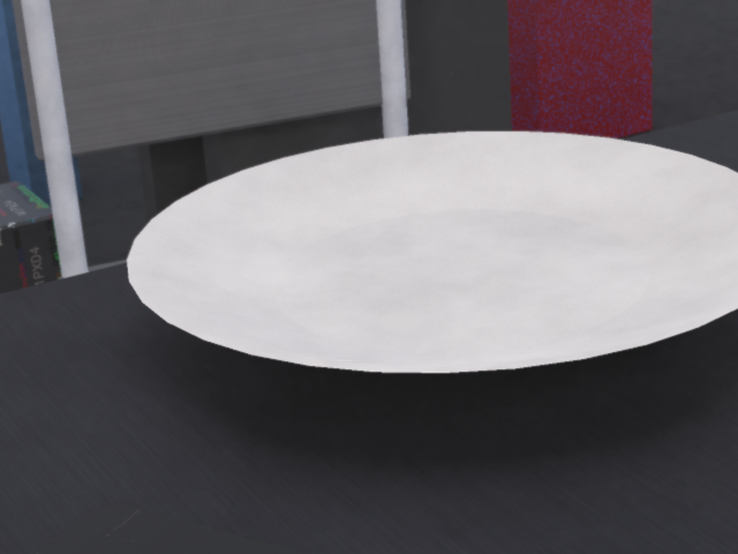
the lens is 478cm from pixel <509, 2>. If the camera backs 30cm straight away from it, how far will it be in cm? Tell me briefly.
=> It works out to 508cm.
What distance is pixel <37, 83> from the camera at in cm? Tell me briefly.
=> 229cm.
